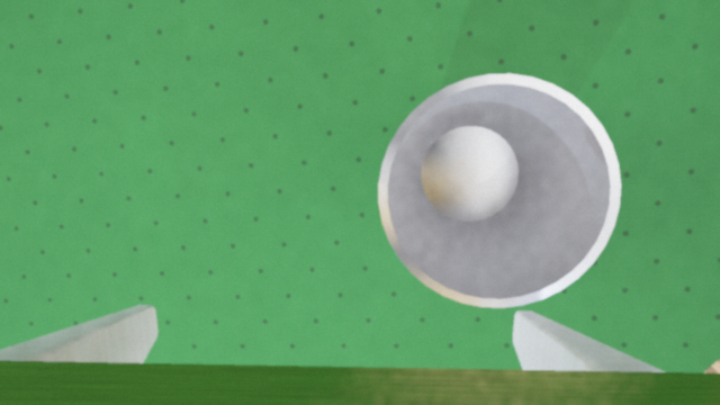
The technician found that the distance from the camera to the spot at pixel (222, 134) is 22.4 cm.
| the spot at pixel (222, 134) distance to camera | 22.4 cm |
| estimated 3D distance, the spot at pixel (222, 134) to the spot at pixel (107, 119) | 5.8 cm |
